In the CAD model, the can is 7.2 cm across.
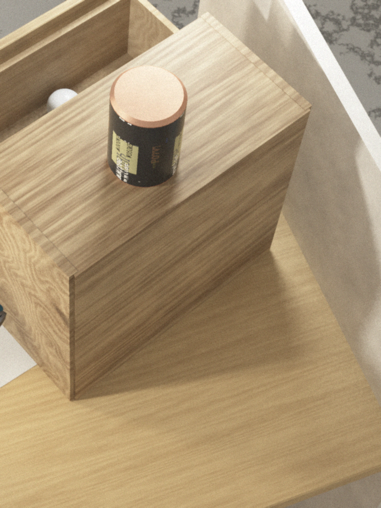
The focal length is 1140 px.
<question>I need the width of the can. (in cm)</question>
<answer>7.2</answer>
